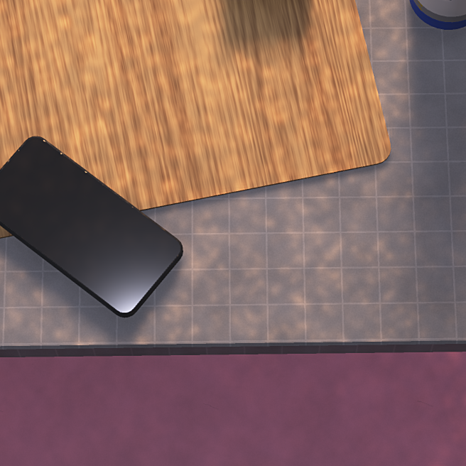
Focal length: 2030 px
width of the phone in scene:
0.07 meters
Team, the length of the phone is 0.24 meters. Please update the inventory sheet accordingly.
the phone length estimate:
0.24 meters
